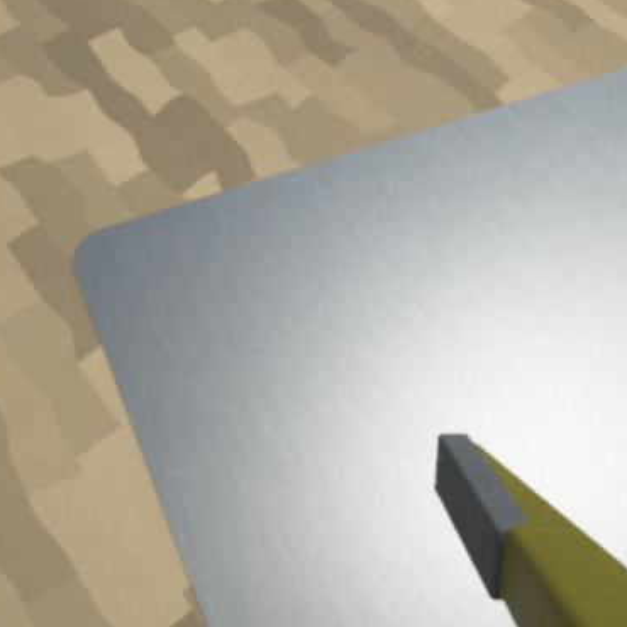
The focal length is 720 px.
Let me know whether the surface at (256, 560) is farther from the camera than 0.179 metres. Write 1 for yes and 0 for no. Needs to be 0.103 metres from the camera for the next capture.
1
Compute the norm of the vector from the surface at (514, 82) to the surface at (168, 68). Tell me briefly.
Around 0.16 metres, point to point.
